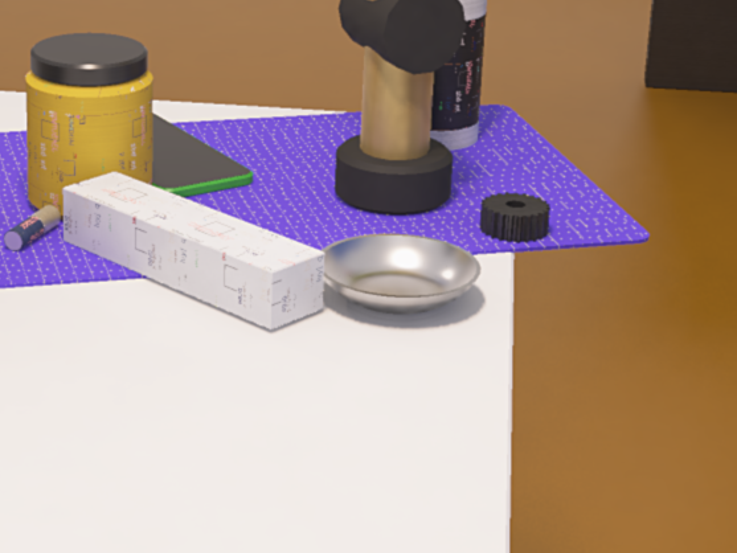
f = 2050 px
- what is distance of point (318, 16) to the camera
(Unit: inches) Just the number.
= 169.7
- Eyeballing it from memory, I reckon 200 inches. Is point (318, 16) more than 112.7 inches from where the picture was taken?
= Yep
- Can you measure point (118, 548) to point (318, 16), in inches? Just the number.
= 134
